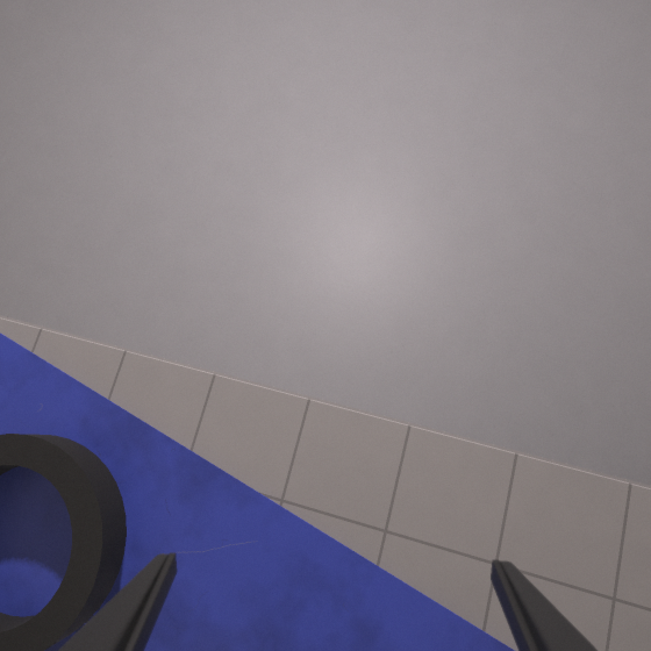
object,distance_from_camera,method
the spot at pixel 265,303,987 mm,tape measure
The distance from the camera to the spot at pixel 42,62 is 1170 mm.
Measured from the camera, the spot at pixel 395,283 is 970 mm away.
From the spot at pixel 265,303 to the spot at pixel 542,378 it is 521 mm.
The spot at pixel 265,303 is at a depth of 987 mm.
